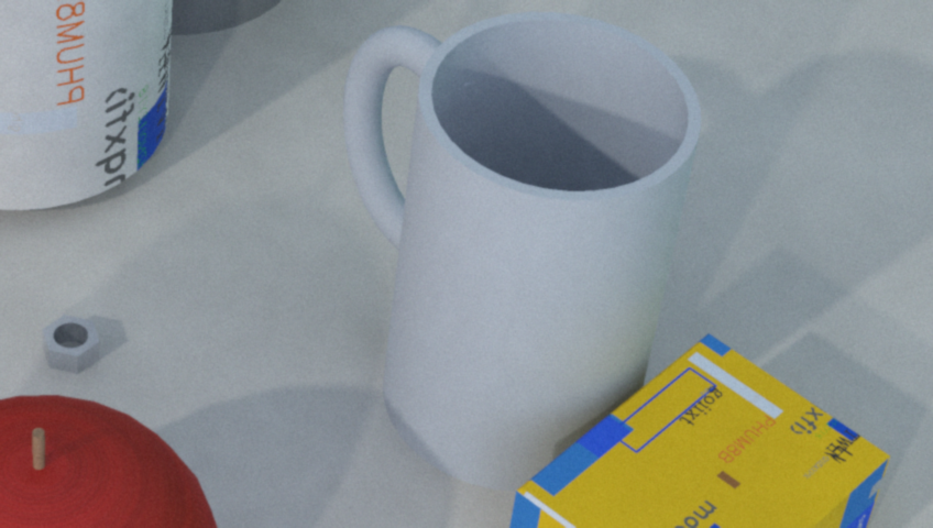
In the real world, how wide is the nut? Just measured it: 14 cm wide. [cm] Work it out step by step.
14 cm can't be right, so I'll go by the picture.
Distance from the camera ≈ 66.6 cm
Opposite edges: (43, 344), (98, 344)
Size in the image = 98 - 43 = 55 px
Focal length ≈ 2660 px
Physical size = distance from the camera × size in the image / focal length = 66.6 × 55 / 2660 = 1.4 cm
